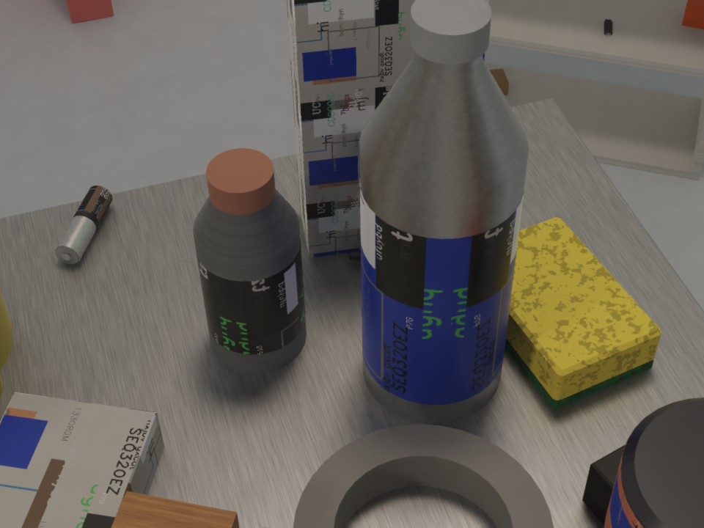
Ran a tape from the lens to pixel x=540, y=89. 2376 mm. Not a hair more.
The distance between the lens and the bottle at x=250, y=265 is 556 mm.
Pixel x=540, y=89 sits 2376 mm from the camera.
